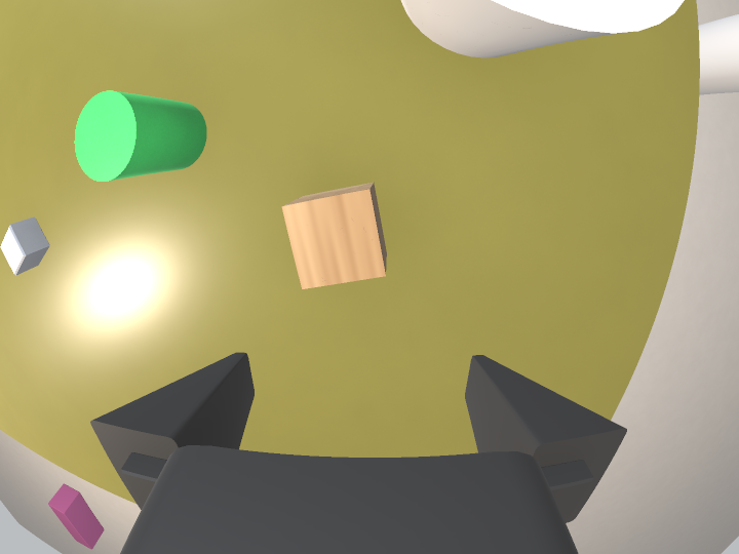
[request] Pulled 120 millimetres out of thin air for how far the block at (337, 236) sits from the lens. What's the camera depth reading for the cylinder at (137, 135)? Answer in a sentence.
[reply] The depth of the cylinder at (137, 135) is 90 millimetres.
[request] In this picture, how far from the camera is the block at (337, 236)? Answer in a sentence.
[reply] The distance between the lens and the block at (337, 236) is 117 millimetres.
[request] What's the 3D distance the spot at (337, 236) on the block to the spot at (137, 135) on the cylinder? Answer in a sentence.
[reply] The straight-line distance between the spot at (337, 236) on the block and the spot at (137, 135) on the cylinder is 73 millimetres.
